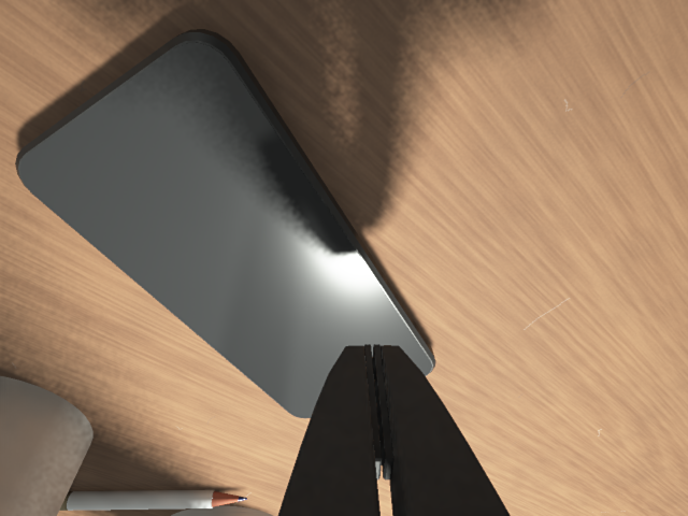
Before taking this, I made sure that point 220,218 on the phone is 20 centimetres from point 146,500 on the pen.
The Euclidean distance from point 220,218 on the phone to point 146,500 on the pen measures 20 centimetres.
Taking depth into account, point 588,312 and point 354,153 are 11.8 centimetres apart.
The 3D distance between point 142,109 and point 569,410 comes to 22.6 centimetres.
